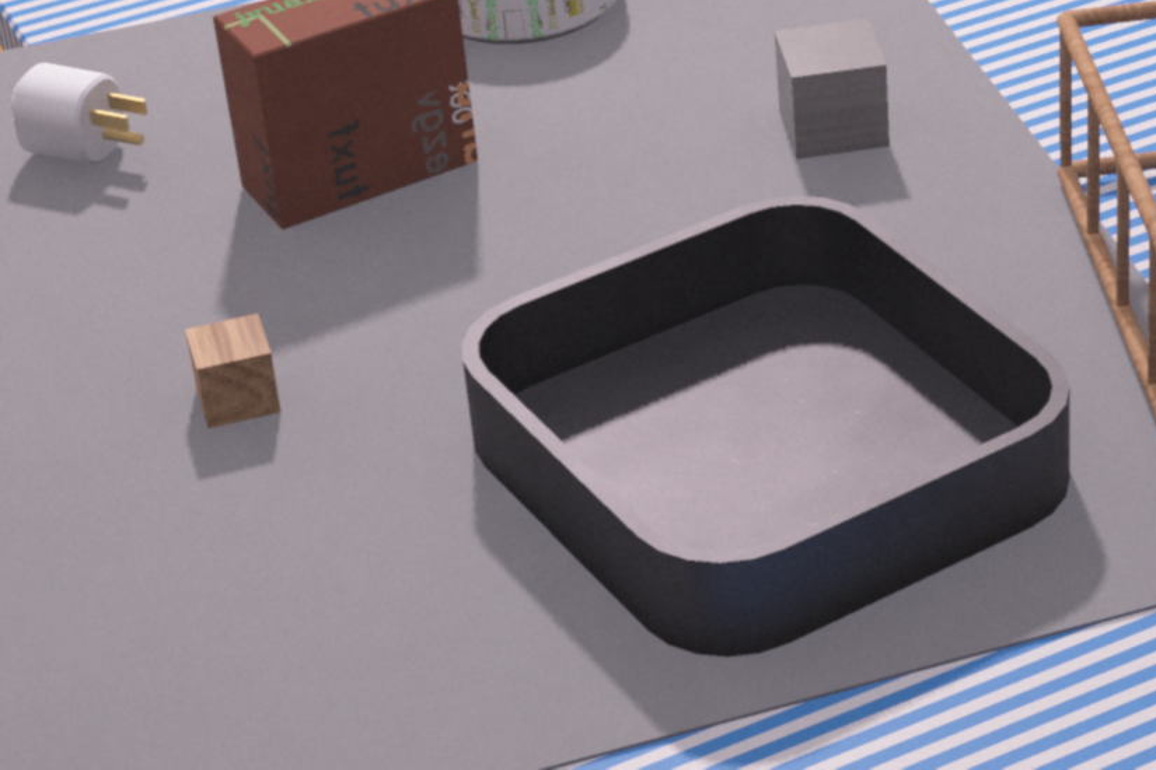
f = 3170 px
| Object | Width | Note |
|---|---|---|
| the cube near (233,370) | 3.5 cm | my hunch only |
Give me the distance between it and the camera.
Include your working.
True size ≈ 2.6 cm
Opposite edges: (195, 379), (272, 362)
Size in the image = √((272 - 195)² + (379 - 362)²) = 79 px
Depth = focal length · true size / size in the image = 3170 · 2.6 / 79 = 104.3 cm
